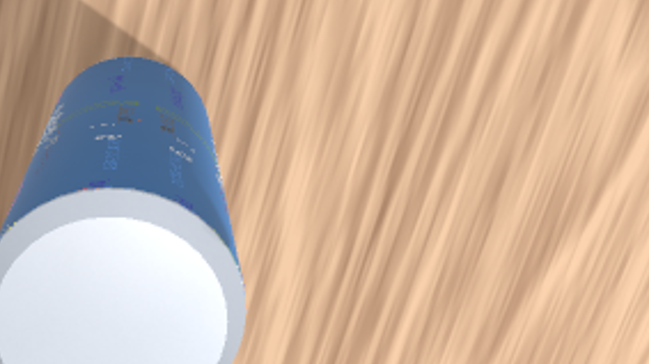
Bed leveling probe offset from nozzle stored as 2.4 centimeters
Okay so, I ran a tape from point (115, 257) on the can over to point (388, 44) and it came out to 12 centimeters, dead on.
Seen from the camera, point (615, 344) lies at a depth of 26.4 centimeters.
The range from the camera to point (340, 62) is 22.1 centimeters.
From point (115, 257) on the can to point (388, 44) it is 12 centimeters.
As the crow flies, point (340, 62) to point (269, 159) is 3.1 centimeters.
